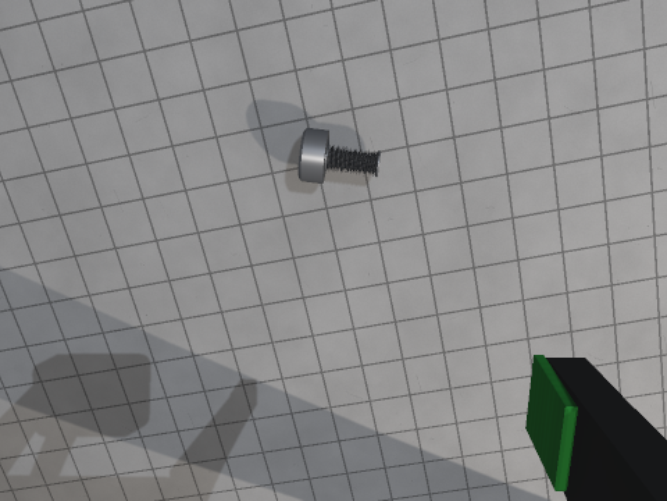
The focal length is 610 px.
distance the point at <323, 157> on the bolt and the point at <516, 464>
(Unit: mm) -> 255 millimeters
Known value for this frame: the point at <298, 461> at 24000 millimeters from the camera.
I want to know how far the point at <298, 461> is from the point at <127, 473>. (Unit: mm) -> It's about 125 millimeters.
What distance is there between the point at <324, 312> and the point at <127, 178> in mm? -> Just about 147 millimeters.
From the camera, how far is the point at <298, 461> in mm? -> It looks closer to 431 millimeters, so I'd double-check that 24000 millimeters.
